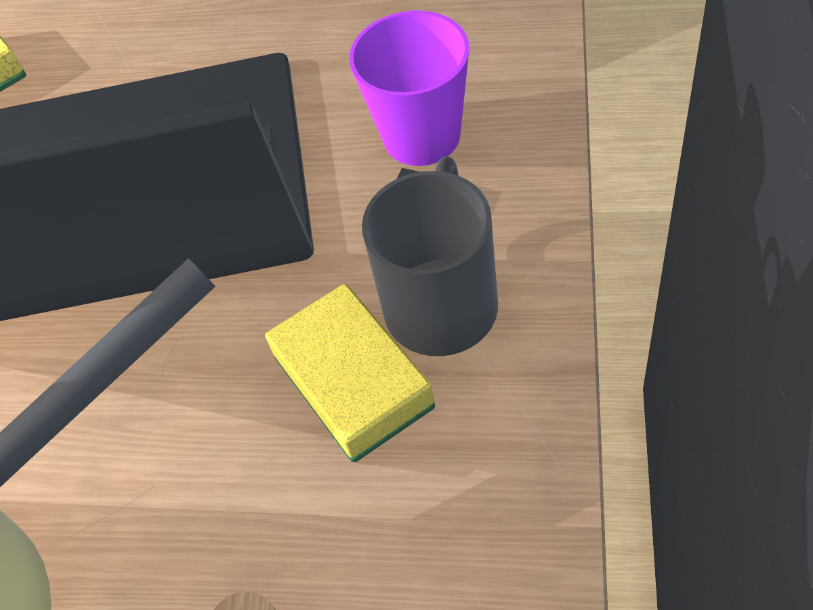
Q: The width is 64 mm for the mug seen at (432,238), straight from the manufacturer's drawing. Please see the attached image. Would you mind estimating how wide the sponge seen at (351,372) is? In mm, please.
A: approximately 57 mm
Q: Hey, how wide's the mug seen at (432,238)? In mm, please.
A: 64 mm
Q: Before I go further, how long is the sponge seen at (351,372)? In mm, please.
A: approximately 88 mm
